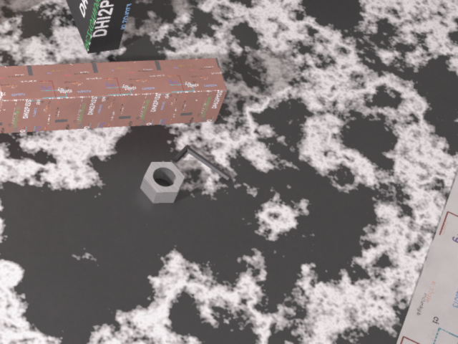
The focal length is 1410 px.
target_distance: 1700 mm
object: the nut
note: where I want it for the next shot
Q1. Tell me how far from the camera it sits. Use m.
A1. 1.24 m.

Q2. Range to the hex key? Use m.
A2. 1.27 m.

